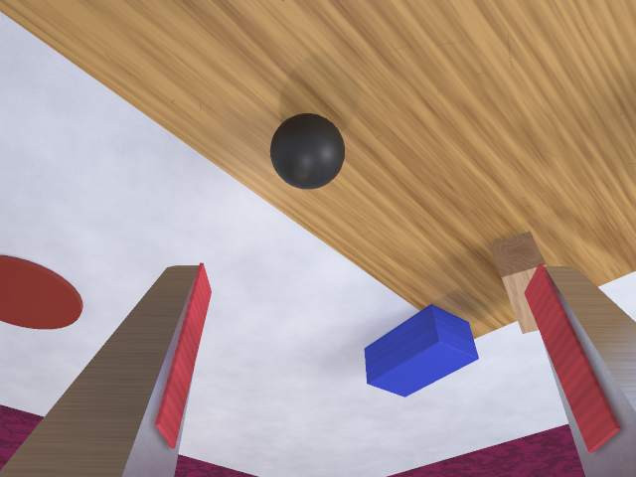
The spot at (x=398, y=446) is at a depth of 54.4 cm.
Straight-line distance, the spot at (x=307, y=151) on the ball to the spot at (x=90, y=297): 23 cm.
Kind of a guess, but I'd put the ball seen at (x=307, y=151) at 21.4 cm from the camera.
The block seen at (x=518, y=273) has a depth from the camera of 26.2 cm.
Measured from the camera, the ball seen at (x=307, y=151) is 19.5 cm away.
